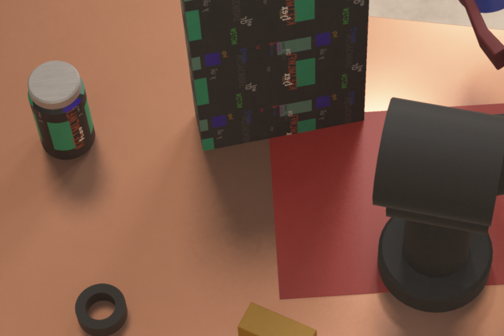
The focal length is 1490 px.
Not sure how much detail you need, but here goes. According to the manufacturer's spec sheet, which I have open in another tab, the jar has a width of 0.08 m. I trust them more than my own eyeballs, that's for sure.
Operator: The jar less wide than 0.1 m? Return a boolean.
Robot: True
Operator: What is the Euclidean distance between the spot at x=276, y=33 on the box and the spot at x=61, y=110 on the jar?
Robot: 0.35 m.
